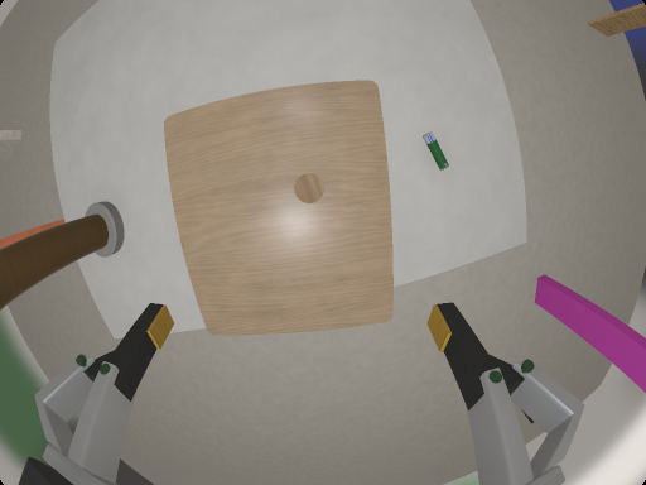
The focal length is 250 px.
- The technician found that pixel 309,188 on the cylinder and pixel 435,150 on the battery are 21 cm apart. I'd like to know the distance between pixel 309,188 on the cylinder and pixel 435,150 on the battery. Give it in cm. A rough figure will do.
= 21
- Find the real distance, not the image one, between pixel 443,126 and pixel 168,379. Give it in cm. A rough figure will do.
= 262
